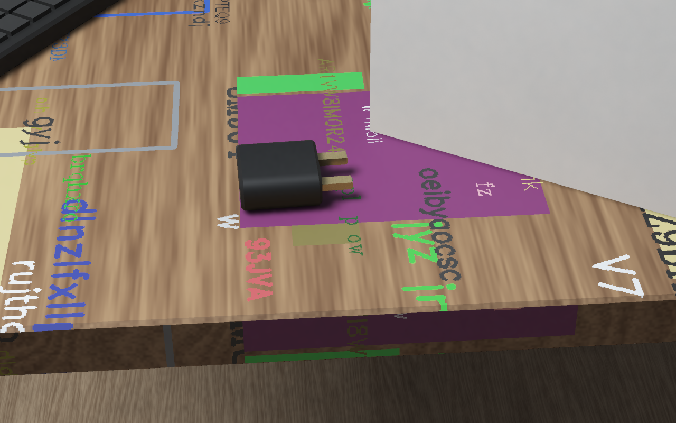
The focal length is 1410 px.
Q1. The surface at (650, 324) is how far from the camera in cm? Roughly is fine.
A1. It's about 65 centimetres away.

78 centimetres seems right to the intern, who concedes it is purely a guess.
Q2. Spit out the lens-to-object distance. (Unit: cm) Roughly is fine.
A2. 65 centimetres, roughly.

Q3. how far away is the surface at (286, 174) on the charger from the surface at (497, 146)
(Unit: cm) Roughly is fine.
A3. Looks like 11 centimetres.

